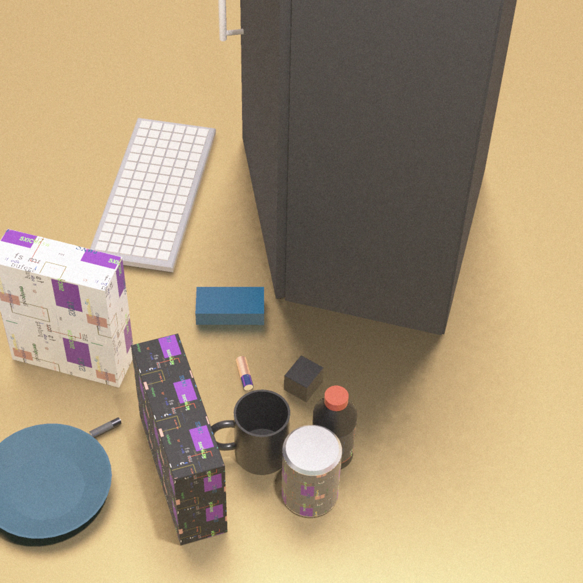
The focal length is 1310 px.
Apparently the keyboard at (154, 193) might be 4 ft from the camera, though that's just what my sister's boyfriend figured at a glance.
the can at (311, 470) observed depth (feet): 5
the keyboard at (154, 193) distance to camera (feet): 7
